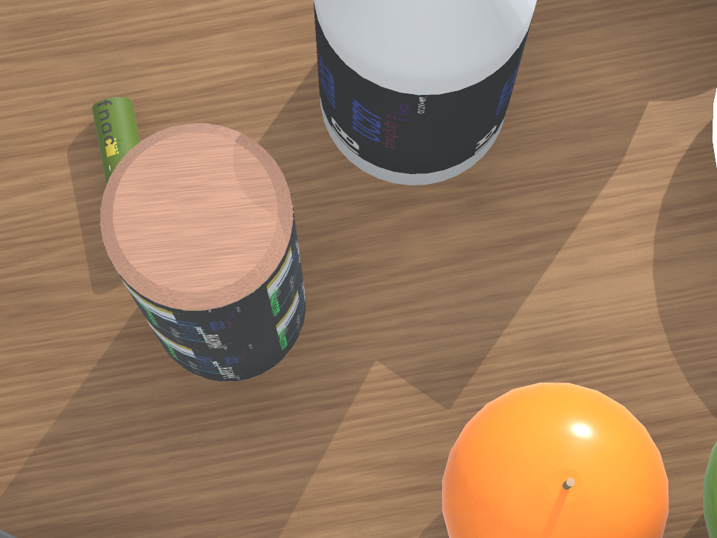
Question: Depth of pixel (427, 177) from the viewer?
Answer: 61.1cm.

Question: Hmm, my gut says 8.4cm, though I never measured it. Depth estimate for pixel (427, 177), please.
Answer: 61.1cm.

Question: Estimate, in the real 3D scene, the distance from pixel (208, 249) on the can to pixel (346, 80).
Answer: 8.8cm.

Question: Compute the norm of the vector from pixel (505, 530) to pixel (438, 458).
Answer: 6.9cm.

